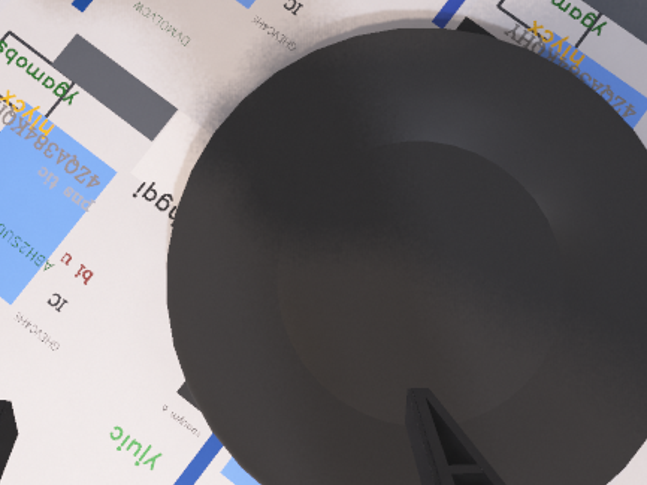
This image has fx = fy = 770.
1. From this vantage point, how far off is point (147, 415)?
33.2 centimeters
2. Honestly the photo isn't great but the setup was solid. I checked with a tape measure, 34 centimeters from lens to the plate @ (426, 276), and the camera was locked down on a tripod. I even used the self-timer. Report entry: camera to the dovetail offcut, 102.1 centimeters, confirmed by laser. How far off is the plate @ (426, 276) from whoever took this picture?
34 centimeters
